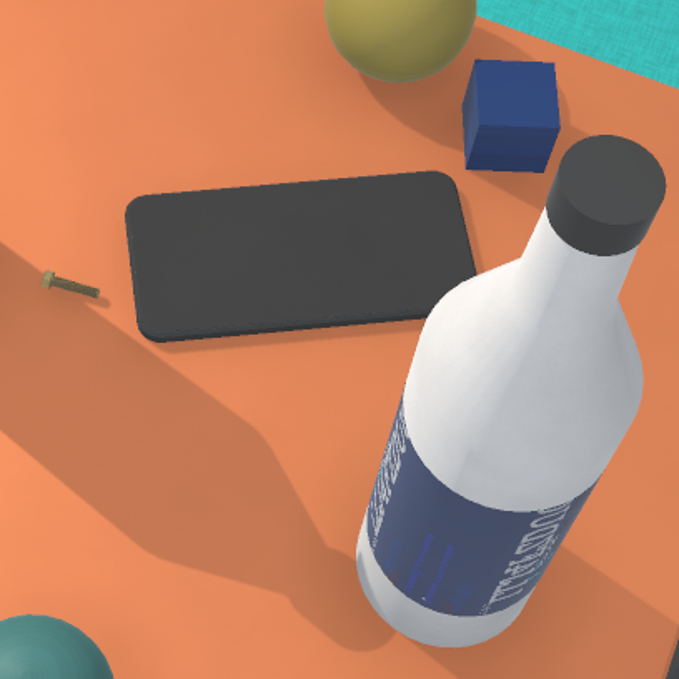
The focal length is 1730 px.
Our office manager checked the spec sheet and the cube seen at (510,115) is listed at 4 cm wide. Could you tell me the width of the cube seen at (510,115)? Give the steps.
Real span ≈ 4.0 cm (as stated)
There's nothing to calculate: the width is 4.0 cm.
